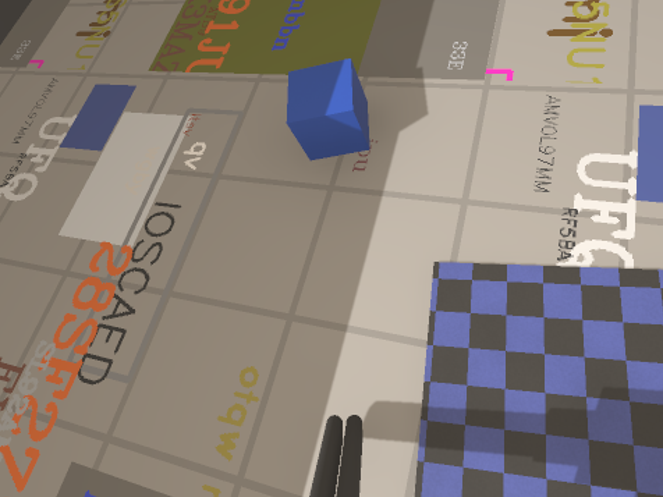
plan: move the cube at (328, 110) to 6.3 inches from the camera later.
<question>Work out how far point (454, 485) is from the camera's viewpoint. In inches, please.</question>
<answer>6.1</answer>
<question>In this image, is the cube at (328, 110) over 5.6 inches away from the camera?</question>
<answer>yes</answer>
